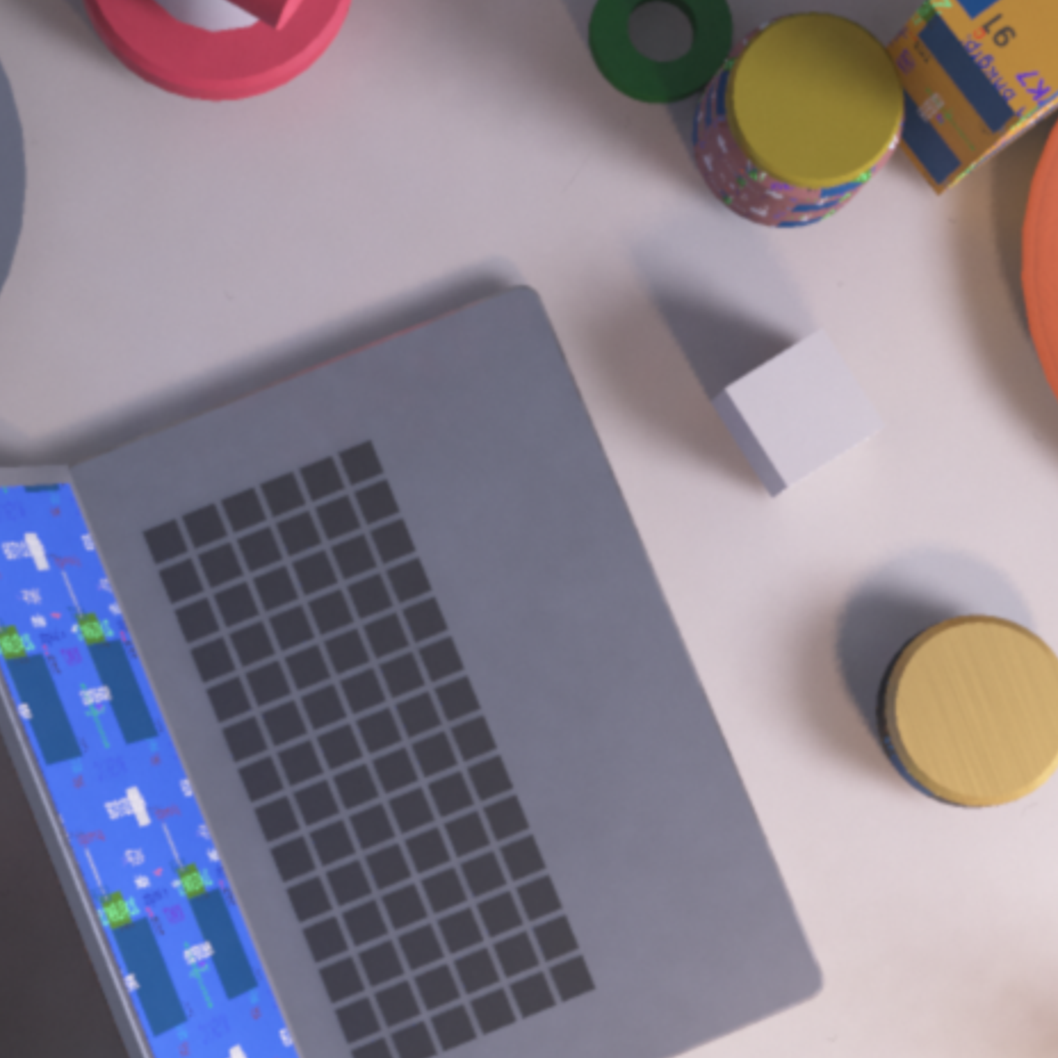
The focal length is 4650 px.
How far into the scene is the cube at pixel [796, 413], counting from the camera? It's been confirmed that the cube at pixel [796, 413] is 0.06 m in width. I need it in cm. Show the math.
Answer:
True size ≈ 6.0 cm (your figure)
Edge pixels: (740, 449), (854, 376)
Size in pixels = sqrt((854 - 740)^2 + (449 - 376)^2) = 135 px
Depth = focal length * true size / size in pixels = 4650 * 6.0 / 135 = 206.7 cm
